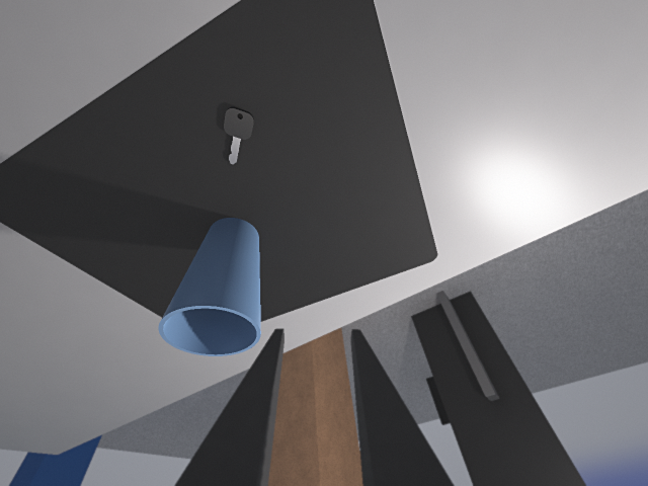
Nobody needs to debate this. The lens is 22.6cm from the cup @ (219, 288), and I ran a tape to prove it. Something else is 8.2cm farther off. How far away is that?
30.8cm.
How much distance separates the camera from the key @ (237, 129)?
24.3cm.
